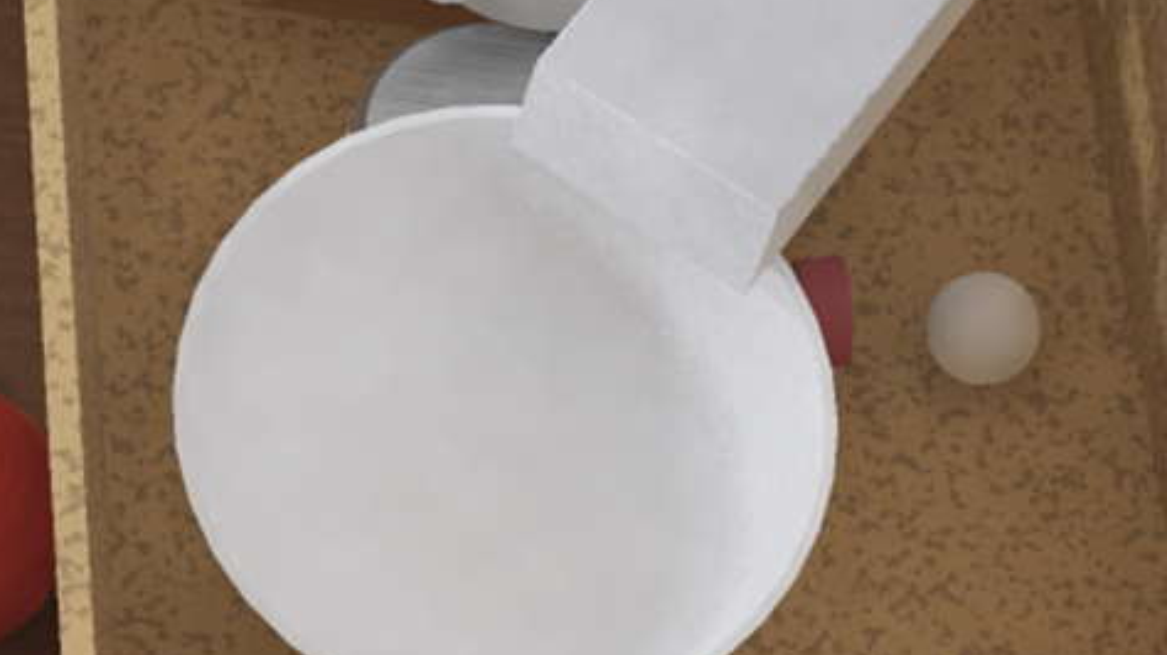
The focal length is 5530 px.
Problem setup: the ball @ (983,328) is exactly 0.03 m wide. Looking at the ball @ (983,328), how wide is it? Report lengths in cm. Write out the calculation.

Actual size ≈ 3.0 cm (from the question)
Answer: 3.0 cm
